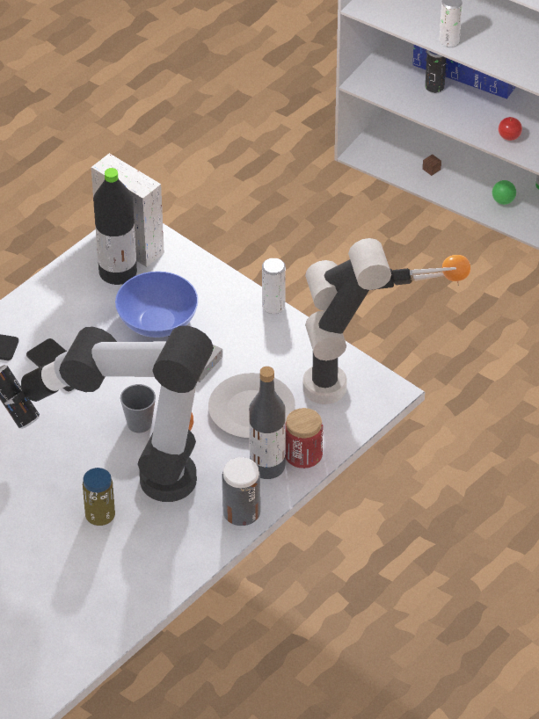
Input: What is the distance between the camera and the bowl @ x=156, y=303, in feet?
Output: 18.4 ft.
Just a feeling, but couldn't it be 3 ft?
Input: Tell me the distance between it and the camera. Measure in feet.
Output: 18.4 ft.
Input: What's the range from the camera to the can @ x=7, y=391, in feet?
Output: 17.1 ft.
